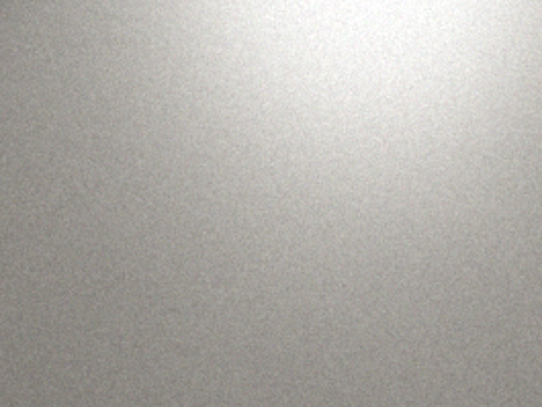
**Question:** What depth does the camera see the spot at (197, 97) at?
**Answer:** approximately 20.6 cm

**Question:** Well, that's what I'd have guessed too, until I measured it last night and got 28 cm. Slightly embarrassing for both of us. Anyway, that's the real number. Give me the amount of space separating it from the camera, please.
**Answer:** 28 cm

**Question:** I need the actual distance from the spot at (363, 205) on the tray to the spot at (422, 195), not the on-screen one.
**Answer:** approximately 1.5 cm

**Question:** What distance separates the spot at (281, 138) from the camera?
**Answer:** approximately 27.3 cm

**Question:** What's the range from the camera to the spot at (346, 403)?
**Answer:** approximately 24.5 cm

